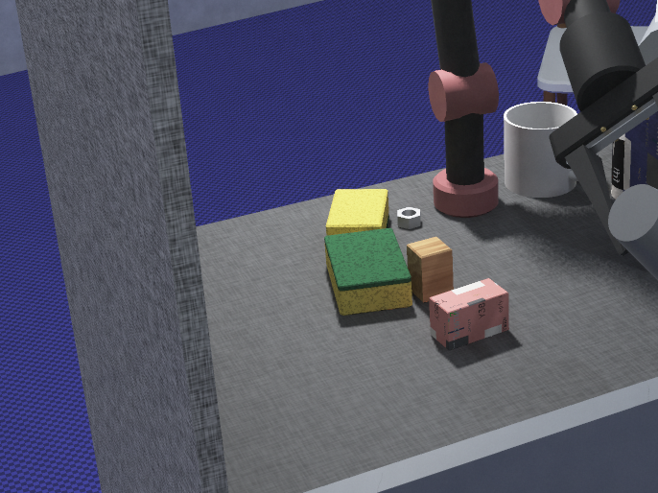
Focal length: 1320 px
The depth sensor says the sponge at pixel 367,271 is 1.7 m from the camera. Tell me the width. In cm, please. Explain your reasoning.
Depth = 170.0 cm (as stated)
Edges: (329, 276), (406, 266)
Size in the image = √((406 − 329)² + (276 − 266)²) = 78 px
True size = depth × size in the image ÷ focal length = 170.0 × 78 ÷ 1320 = 10.0 cm
